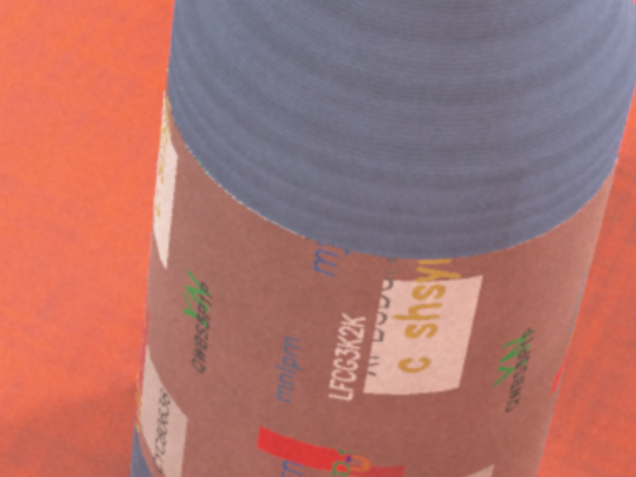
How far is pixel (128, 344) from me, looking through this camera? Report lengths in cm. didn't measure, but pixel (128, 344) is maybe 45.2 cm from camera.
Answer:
35.7
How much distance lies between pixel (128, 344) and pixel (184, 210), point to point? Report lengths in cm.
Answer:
7
